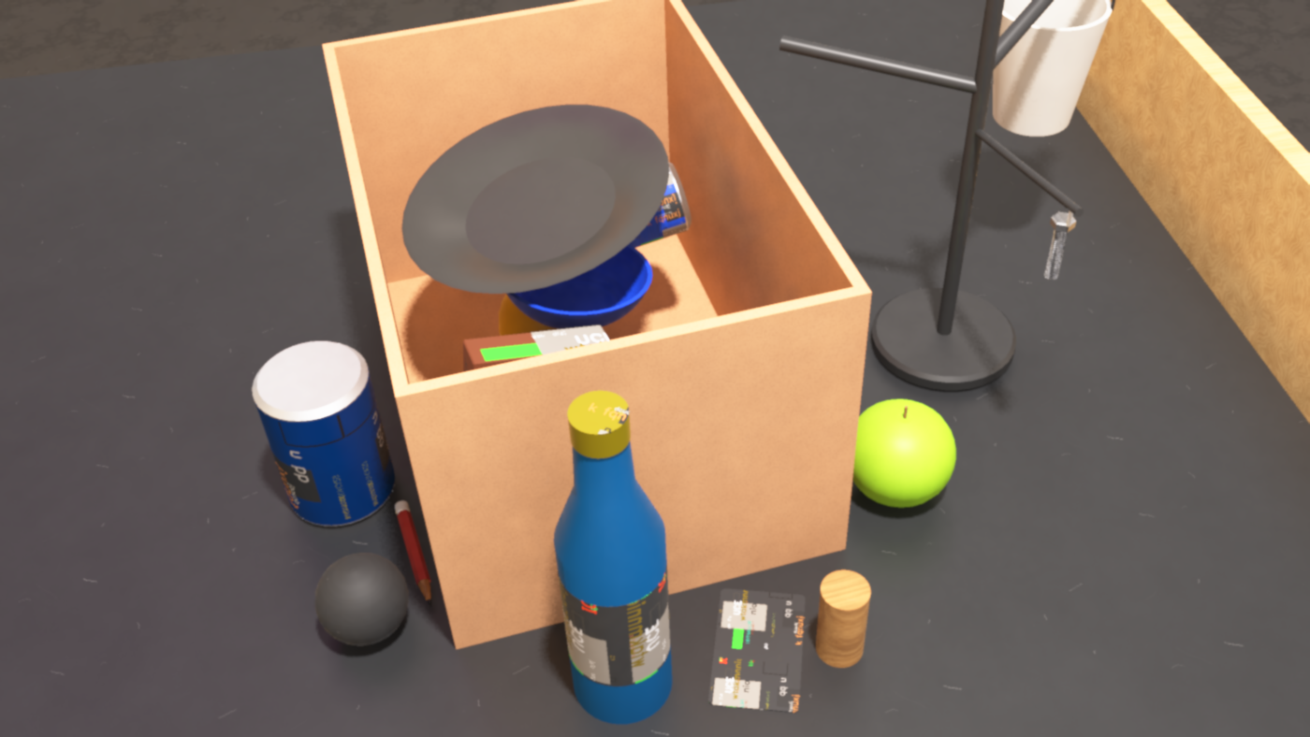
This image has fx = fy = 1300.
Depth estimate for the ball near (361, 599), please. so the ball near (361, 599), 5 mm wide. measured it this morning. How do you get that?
5 mm can't be right, so I'll go by the picture.
True span: about 5.5 cm
Endpoints: (315, 599), (408, 599)
Apparent span = 408 - 315 = 93 px
Depth = focal length * true span / apparent span = 1300 * 5.5 / 93 = 76.9 cm
